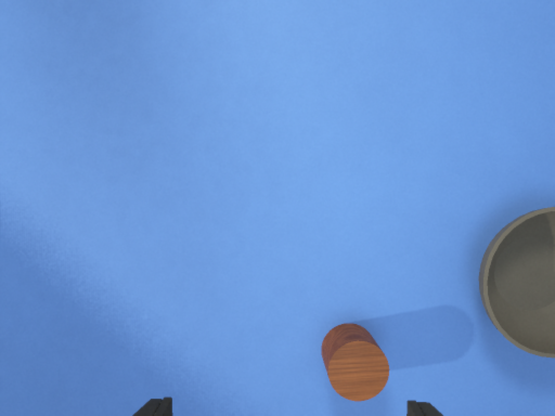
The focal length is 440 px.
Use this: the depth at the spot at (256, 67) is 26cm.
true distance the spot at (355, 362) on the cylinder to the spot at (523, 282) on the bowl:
12cm
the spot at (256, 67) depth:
26cm
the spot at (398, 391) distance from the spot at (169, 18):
26cm
